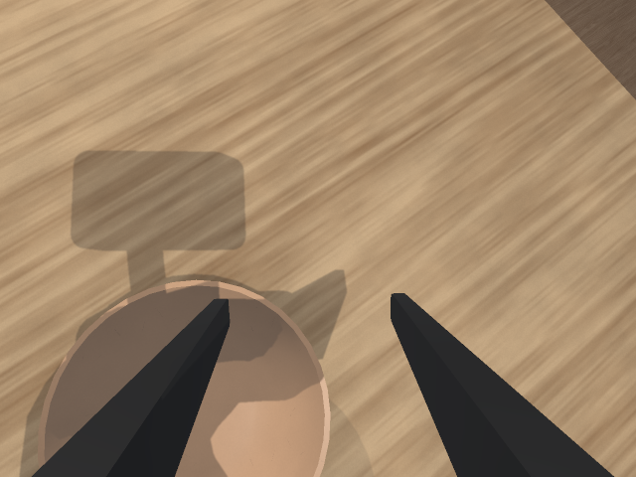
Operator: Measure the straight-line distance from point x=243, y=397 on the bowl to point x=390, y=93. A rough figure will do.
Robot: About 22cm, straight-line.
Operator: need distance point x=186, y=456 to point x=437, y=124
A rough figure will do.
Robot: 26cm
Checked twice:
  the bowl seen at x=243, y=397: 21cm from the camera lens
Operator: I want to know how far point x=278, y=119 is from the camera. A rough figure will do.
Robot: 25cm.
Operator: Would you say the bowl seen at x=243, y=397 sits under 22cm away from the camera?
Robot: Yes
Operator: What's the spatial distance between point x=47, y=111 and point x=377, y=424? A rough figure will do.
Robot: Straight line: 27cm.
